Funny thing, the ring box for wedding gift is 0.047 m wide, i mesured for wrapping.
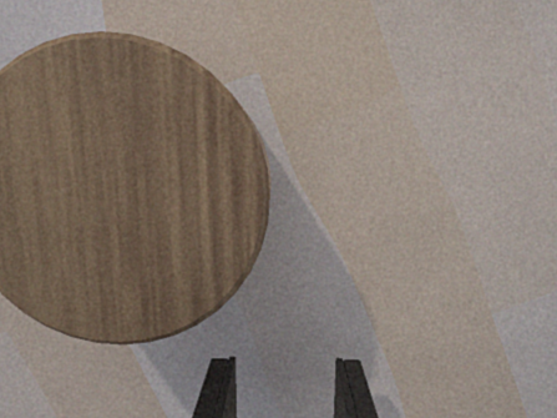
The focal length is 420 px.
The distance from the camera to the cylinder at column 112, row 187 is 0.067 m.
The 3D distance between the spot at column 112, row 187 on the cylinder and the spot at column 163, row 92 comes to 0.017 m.
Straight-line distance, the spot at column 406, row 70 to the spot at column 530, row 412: 0.089 m.
